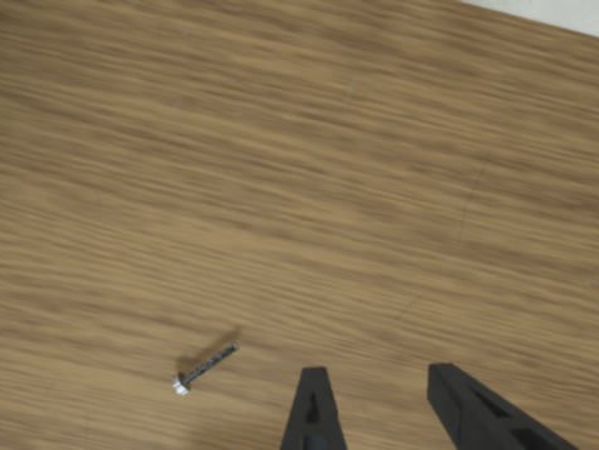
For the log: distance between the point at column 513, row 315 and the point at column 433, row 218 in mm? about 44 mm
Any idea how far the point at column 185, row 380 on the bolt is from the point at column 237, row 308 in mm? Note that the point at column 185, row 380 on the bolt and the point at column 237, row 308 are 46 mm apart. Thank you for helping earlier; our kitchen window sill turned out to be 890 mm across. 46 mm
